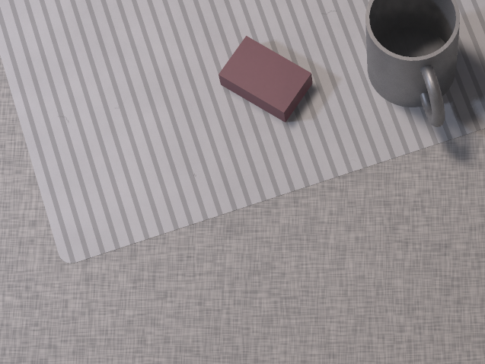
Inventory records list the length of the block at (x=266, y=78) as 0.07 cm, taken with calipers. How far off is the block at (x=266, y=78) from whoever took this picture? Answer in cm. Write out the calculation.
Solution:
0.07 cm can't be right, so I'll go by the picture.
True size ≈ 6.5 cm
Edge pixels: (230, 57), (301, 99)
Size in the image = sqrt((301 - 230)^2 + (99 - 57)^2) = 82 px
Focal length ≈ 1800 px
Distance from the camera = focal length * true size / size in the image = 1800 * 6.5 / 82 = 142.7 cm
